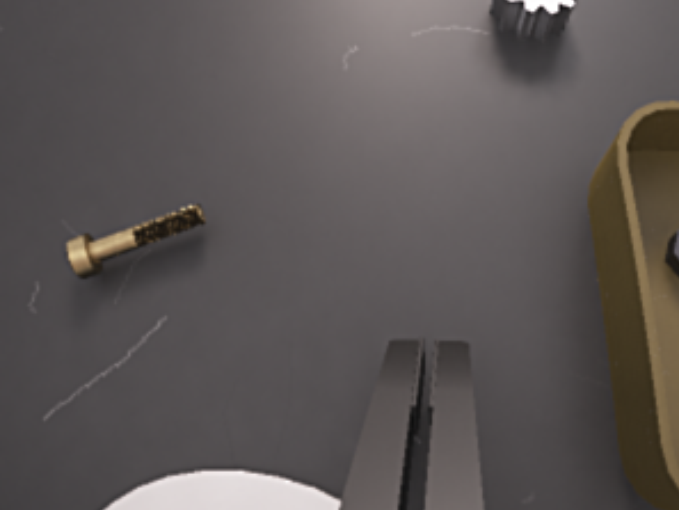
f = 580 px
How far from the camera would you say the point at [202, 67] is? 182 millimeters.
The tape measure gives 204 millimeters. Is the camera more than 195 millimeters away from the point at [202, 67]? Yes.
